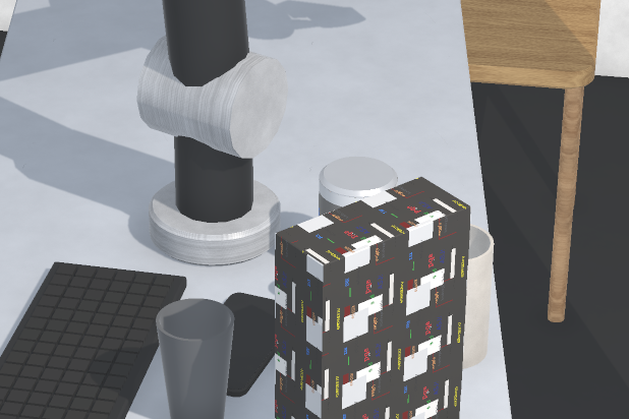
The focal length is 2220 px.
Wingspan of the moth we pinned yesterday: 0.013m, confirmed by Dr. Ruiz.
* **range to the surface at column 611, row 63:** 4.41m.
